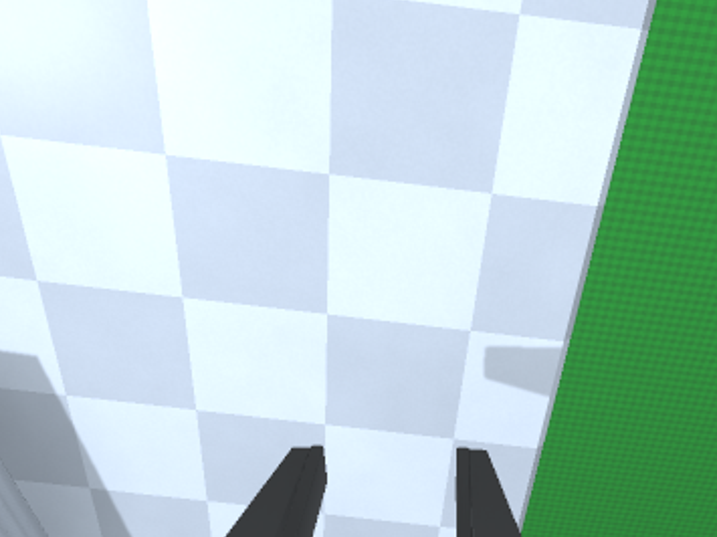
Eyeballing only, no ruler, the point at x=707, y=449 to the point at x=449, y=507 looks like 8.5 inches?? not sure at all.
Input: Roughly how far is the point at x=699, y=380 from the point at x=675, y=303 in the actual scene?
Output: 8.2 inches
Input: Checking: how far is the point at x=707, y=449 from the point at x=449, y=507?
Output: Close to 50.6 inches.
